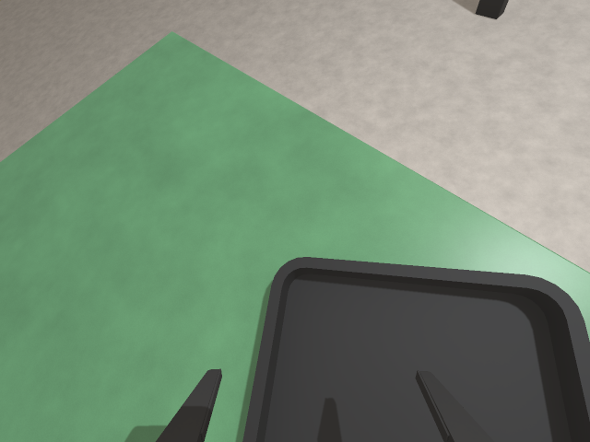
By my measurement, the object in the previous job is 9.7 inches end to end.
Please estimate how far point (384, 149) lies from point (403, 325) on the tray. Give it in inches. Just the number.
37

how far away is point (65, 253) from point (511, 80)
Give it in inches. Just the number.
54.8

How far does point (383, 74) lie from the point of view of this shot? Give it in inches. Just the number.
46.6

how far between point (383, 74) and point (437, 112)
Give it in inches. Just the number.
12.2

